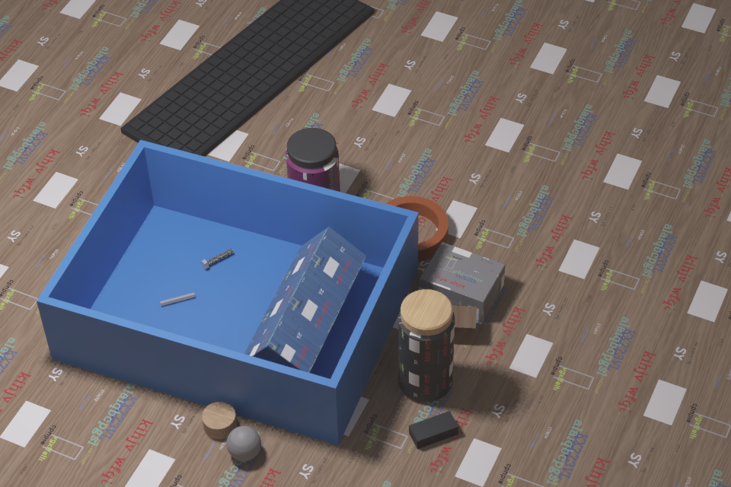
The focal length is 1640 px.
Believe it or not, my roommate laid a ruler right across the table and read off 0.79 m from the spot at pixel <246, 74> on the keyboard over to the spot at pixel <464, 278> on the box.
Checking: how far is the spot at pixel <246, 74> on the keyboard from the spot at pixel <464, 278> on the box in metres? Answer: 0.79 m
